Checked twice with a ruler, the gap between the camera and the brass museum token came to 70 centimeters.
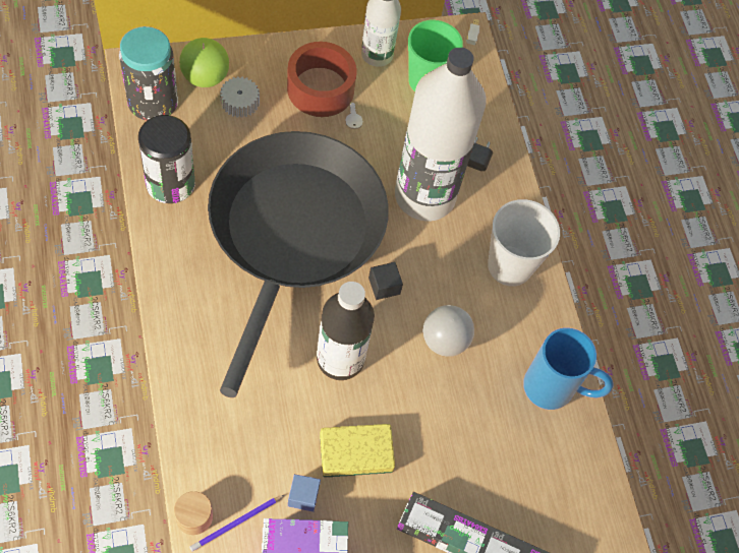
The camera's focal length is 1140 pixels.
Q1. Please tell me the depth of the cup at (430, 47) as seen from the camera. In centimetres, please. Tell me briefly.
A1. Maybe 166 centimeters.

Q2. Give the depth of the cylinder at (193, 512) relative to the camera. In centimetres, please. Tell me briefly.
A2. Somewhere near 133 centimeters.

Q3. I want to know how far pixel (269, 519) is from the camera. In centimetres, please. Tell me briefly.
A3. About 132 centimeters.

